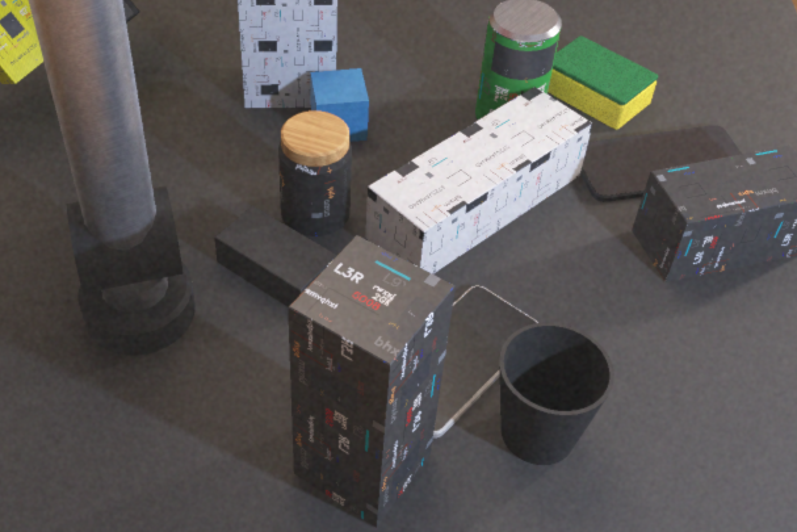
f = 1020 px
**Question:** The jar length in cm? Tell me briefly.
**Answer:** It's about 11 cm long.

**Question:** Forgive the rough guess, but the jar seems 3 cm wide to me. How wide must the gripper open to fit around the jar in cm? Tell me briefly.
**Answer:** About 6 cm across.

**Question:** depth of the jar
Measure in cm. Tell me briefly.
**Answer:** About 85 cm from the camera.

